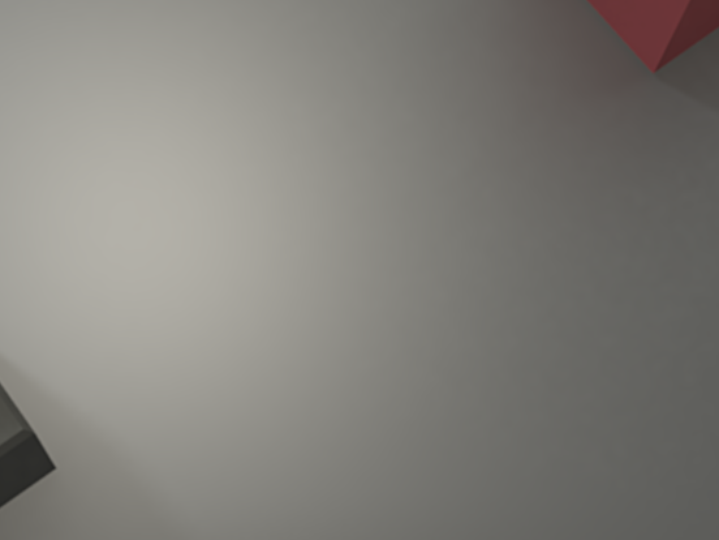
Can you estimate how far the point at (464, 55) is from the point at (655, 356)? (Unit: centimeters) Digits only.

10.9

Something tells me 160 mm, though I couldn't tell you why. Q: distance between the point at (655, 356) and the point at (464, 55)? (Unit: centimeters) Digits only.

10.9

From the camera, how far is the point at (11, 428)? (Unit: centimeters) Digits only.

39.7

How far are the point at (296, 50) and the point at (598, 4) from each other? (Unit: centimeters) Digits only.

9.4

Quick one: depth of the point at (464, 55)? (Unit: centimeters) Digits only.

49

